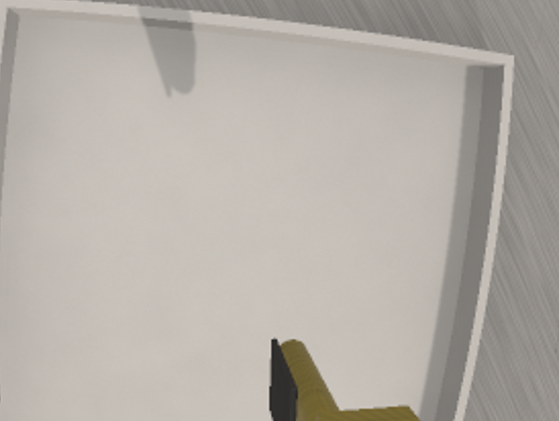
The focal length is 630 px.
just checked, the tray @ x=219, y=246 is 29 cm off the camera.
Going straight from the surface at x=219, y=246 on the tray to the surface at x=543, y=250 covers 17.3 cm.
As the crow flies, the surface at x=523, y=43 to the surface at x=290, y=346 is 20.4 cm.
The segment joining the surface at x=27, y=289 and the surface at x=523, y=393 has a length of 26.8 cm.
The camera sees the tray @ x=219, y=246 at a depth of 29 cm.
